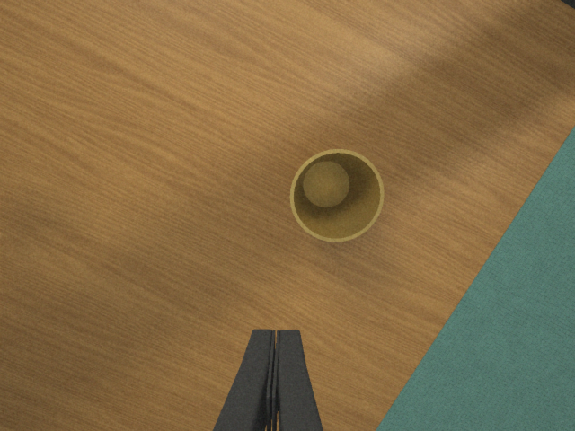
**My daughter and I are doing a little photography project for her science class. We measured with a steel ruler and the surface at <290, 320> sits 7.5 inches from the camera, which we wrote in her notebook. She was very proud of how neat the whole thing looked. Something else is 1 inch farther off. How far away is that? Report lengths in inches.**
8.5 inches

